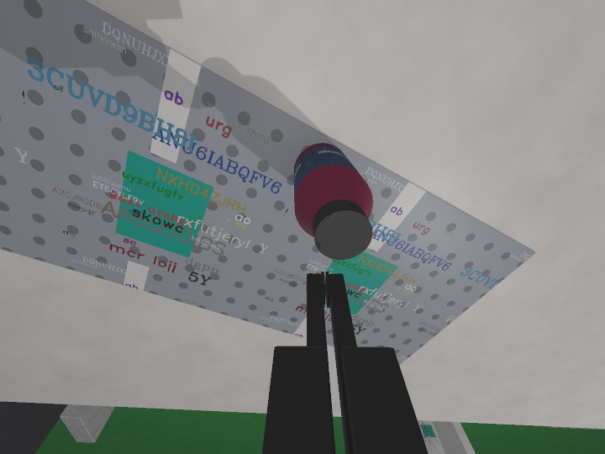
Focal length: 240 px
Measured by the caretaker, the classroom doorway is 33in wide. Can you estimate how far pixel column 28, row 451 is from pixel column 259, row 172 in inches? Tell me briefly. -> Around 72.8in, point to point.
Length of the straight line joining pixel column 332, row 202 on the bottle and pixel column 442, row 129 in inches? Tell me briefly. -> 5.9in
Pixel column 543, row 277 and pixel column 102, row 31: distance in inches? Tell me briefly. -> Around 19.6in.
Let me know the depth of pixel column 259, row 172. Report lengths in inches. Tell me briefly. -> The camera is 8.5in from pixel column 259, row 172.
